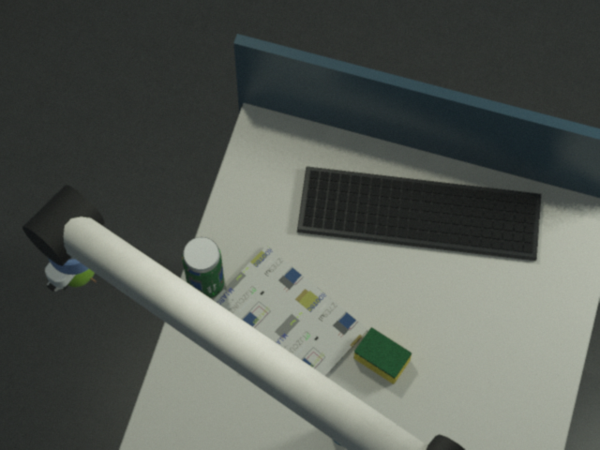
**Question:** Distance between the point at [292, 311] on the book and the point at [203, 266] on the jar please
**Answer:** Roughly 0.2 m.

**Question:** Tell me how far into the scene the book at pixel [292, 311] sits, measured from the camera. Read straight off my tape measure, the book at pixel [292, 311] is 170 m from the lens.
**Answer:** It looks closer to 2.55 m, so I'd double-check that 170 m.

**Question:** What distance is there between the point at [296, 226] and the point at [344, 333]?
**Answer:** Roughly 0.23 m.

